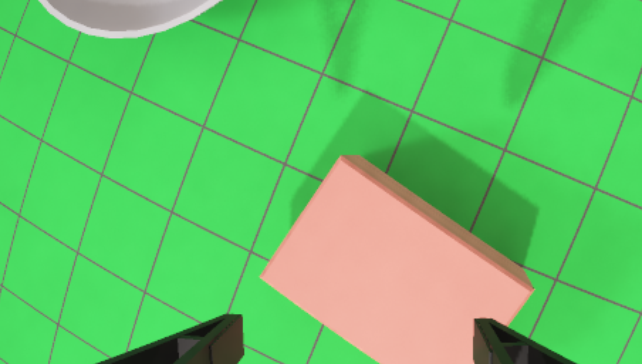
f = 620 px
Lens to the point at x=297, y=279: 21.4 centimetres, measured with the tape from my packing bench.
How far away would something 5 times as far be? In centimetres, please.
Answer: 107 cm
